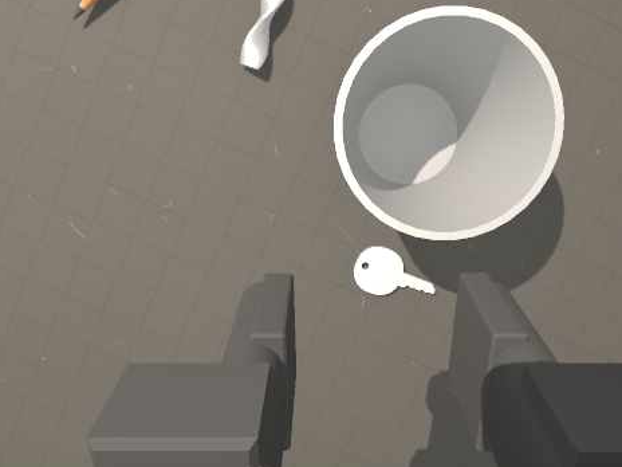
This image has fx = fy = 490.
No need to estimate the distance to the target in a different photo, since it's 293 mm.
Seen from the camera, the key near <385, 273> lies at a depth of 257 mm.
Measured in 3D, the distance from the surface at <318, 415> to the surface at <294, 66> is 189 mm.
